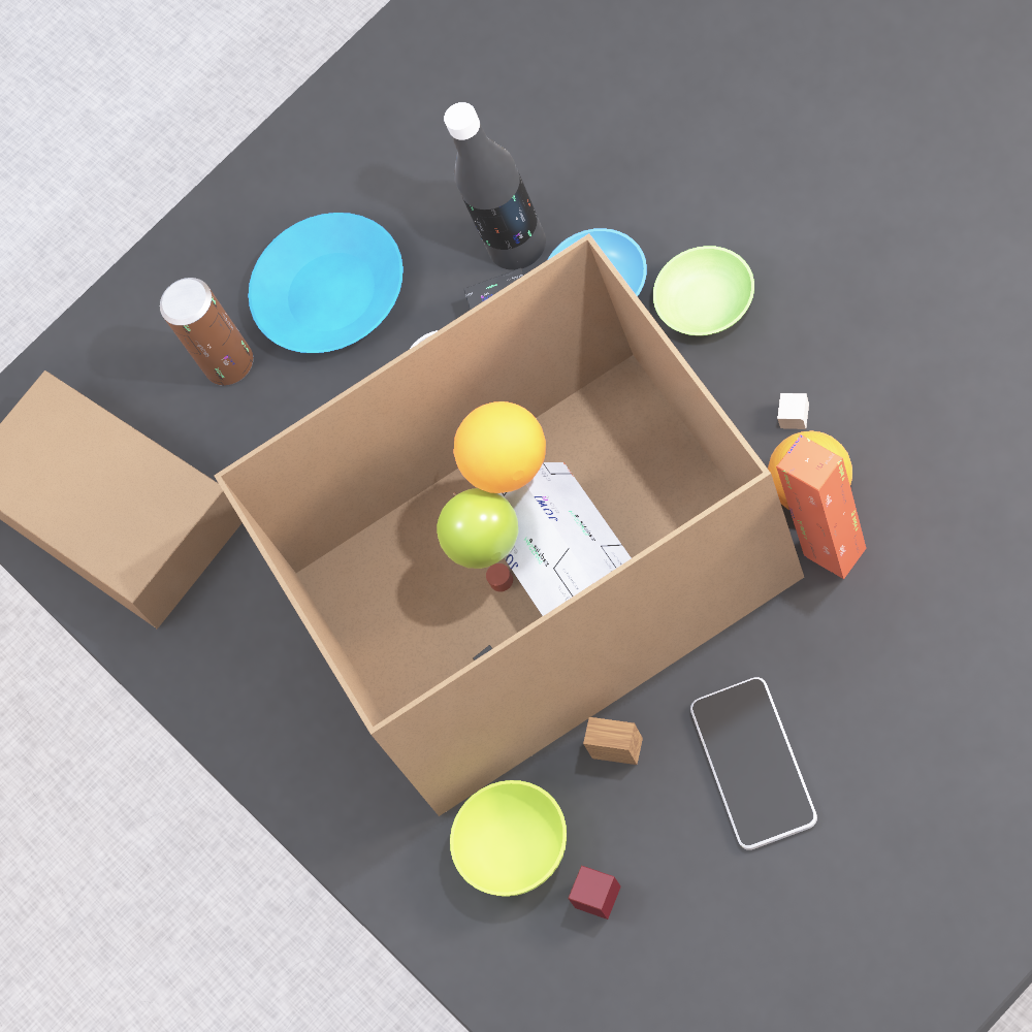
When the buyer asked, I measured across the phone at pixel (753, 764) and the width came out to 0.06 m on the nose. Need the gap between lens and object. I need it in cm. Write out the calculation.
Actual span ≈ 6.0 cm (as stated)
Opposite edges: (715, 777), (790, 749)
Span in pixels = sqrt((790 - 715)^2 + (777 - 749)^2) = 80 px
Focal length ≈ 2450 px
Depth = focal length * actual span / span in pixels = 2450 * 6.0 / 80 = 183.8 cm
